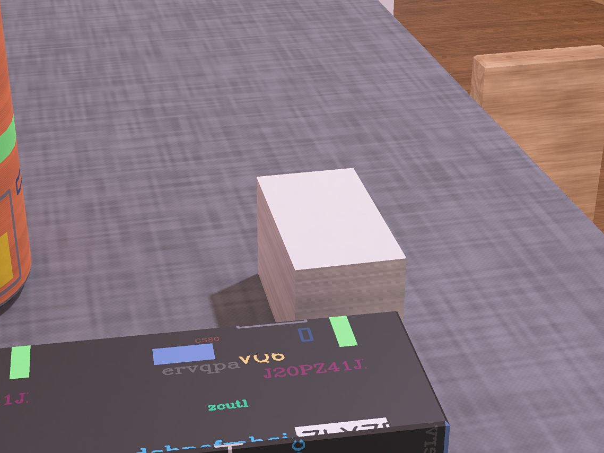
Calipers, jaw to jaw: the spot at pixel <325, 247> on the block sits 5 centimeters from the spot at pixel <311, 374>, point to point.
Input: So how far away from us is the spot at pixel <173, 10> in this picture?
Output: 50.2 centimeters.
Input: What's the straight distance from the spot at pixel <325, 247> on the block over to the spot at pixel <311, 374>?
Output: 5 centimeters.
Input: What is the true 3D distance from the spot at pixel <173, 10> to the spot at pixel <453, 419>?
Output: 29.4 centimeters.
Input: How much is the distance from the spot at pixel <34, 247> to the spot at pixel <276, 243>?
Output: 8.1 centimeters.
